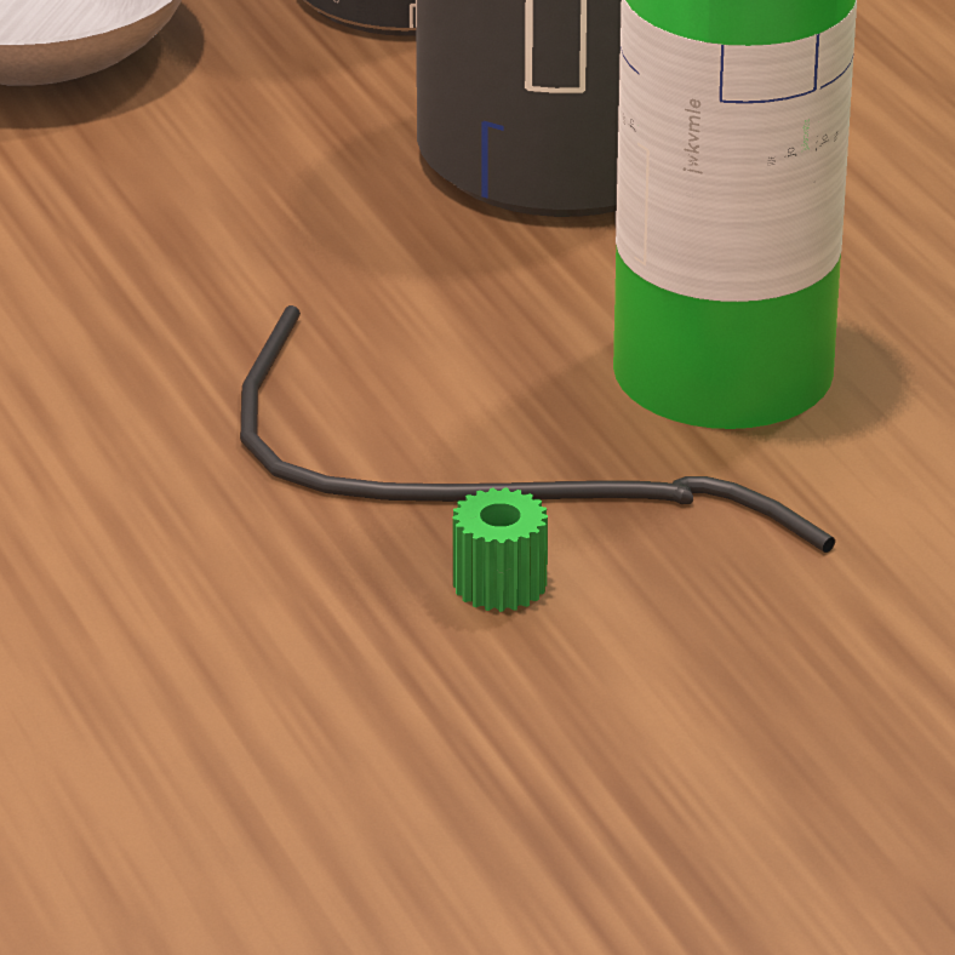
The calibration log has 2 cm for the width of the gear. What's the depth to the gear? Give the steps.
Physical span ≈ 2.0 cm (given)
Endpoints: (453, 550), (547, 550)
Span in the image = 547 − 453 = 94 px
Focal length ≈ 3930 px
Distance = focal length × physical span ÷ span in the image = 3930 × 2.0 ÷ 94 = 83.6 cm
